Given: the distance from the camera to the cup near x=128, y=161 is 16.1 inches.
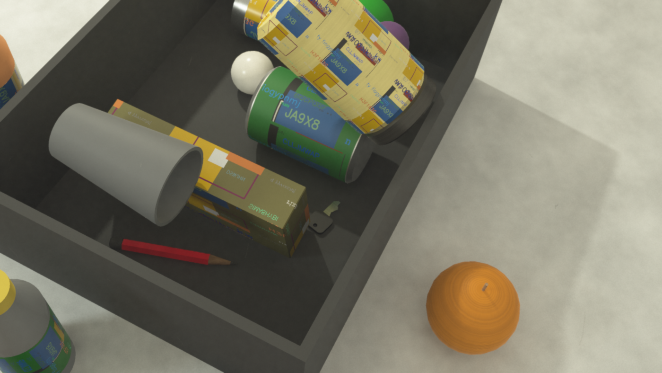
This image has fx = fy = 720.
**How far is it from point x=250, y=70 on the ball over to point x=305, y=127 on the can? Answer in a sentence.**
It comes to 3.2 inches.

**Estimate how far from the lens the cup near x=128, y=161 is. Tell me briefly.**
Depth: 16.1 inches.

